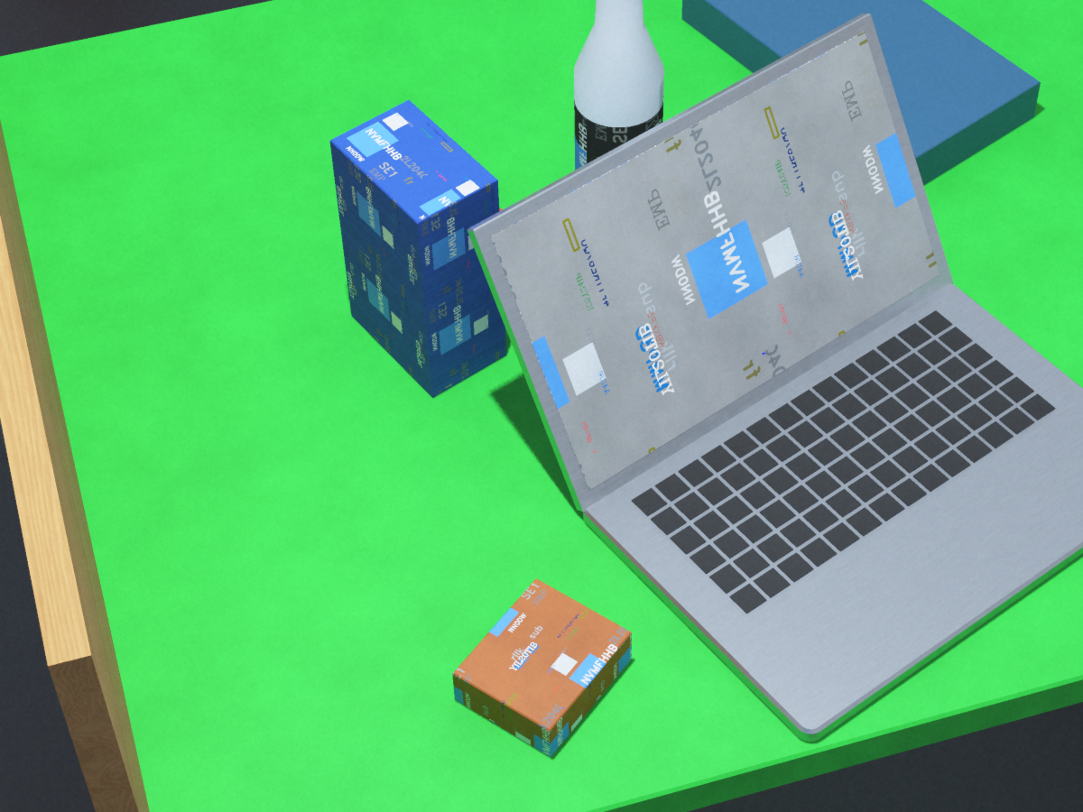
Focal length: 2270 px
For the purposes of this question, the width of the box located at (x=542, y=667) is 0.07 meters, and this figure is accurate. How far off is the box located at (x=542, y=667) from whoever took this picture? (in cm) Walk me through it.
True size = 7.0 cm (given)
Endpoints: (494, 626), (591, 705)
Size in the image = sqrt((591 - 494)**2 + (705 - 626)**2) = 125 px
Depth = focal length * true size / size in the image = 2270 * 7.0 / 125 = 127.1 cm
